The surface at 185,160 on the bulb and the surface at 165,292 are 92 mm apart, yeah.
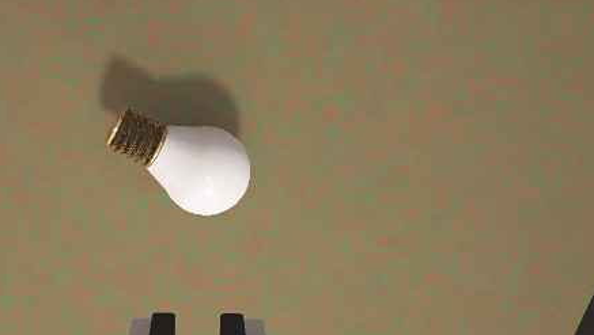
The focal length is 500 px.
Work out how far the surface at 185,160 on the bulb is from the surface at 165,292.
92 mm
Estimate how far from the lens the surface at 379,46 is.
That's 253 mm.
